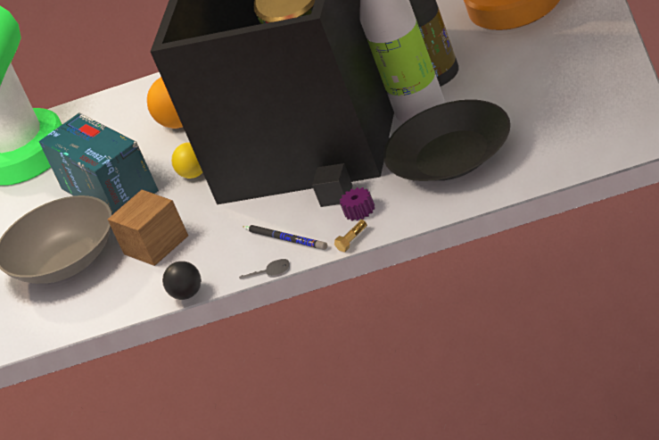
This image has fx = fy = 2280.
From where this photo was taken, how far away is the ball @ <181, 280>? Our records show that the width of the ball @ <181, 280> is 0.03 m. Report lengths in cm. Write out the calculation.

Physical size: about 3.0 cm (given)
Endpoints: (162, 280), (201, 280)
Apparent size = 201 - 162 = 39 px
Distance = focal length * physical size / apparent size = 2280 * 3.0 / 39 = 175.4 cm
